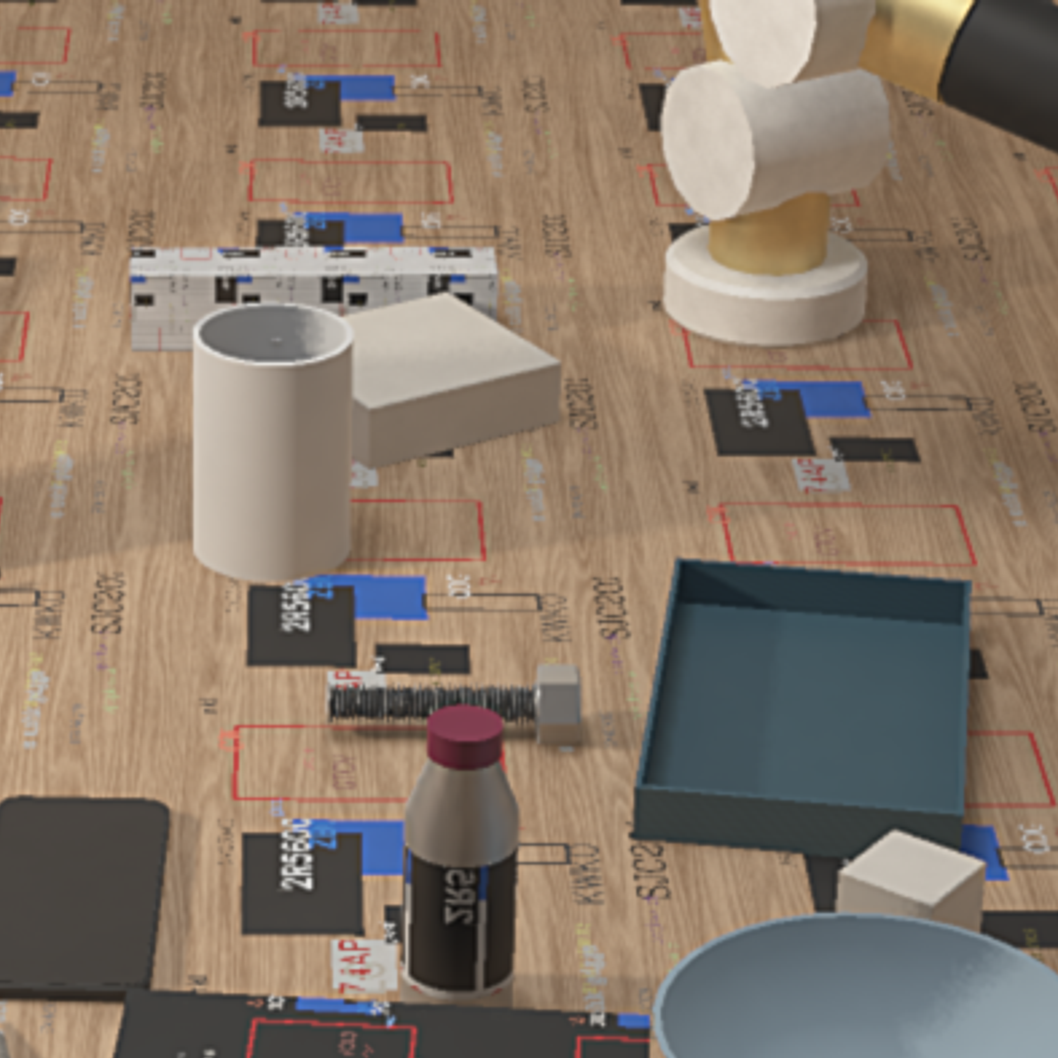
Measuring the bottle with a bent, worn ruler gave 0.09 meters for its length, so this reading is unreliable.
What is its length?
About 0.12 meters, I think.
